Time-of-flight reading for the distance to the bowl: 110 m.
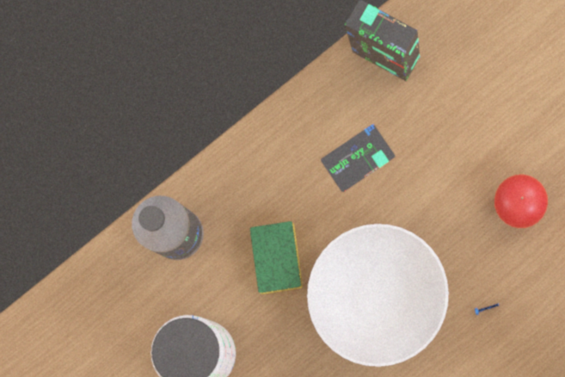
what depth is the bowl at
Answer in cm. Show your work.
110 m can't be right, so I'll go by the picture.
Actual size ≈ 17.9 cm
Edges: (308, 294), (447, 294)
Size in the image = 447 - 308 = 139 px
Focal length ≈ 1800 px
Depth = focal length × actual size / size in the image = 1800 × 17.9 / 139 = 231.8 cm
